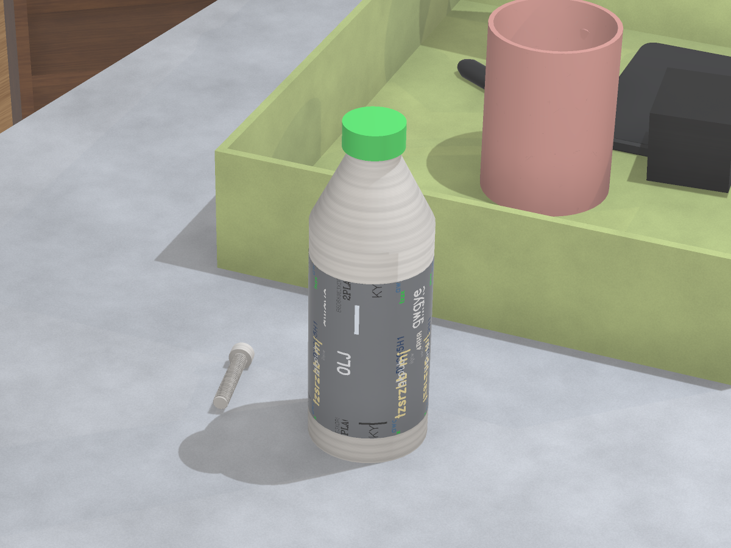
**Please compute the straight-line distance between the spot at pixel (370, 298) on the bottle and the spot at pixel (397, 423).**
7.6 cm

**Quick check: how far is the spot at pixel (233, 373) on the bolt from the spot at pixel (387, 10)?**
36.1 cm

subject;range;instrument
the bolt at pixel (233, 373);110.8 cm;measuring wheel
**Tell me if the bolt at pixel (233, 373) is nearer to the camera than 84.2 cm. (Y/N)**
N

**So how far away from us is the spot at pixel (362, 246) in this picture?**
99.7 cm

